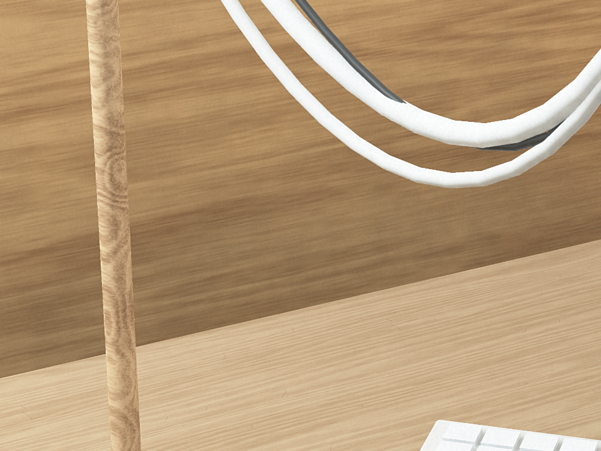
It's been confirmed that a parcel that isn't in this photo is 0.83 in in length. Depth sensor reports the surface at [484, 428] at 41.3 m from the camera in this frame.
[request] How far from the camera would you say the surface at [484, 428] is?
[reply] It looks closer to 41.3 in, so I'd double-check that 41.3 m.
